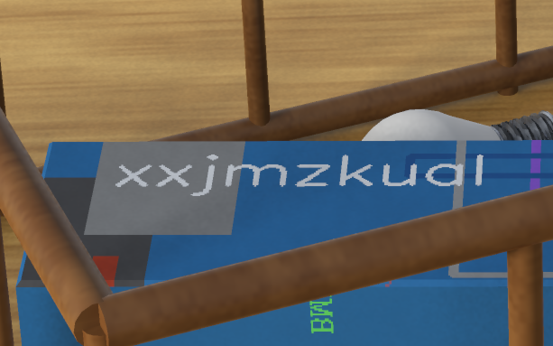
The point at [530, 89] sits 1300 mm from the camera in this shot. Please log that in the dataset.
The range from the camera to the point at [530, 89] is 1300 mm.
